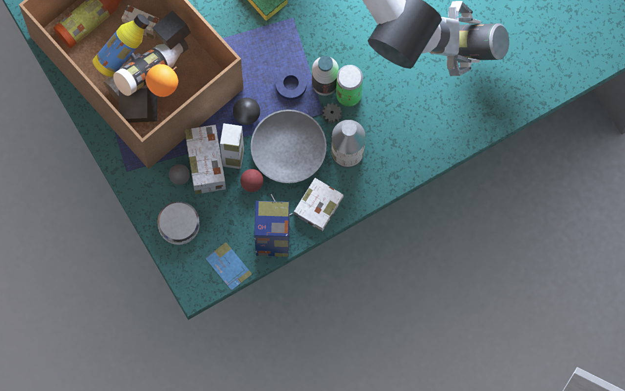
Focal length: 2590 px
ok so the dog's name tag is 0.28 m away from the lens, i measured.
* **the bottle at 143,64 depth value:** 5.2 m.
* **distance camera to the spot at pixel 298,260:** 6 m.
